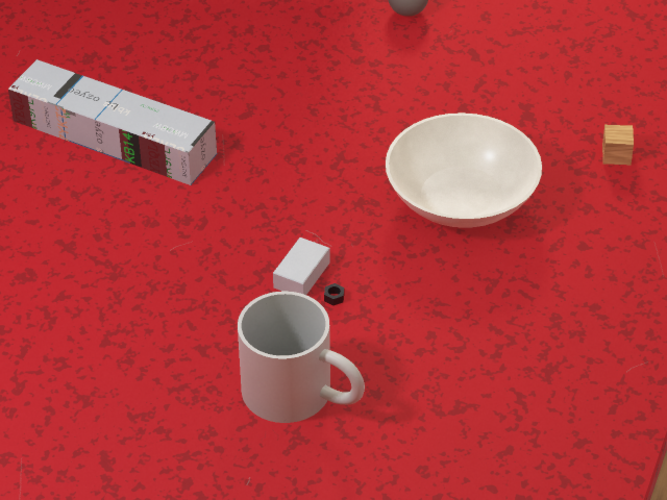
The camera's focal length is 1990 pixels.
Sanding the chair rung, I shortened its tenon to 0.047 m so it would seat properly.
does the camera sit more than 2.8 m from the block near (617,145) no
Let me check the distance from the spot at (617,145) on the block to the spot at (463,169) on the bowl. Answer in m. about 0.14 m
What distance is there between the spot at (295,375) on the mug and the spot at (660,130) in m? about 0.47 m
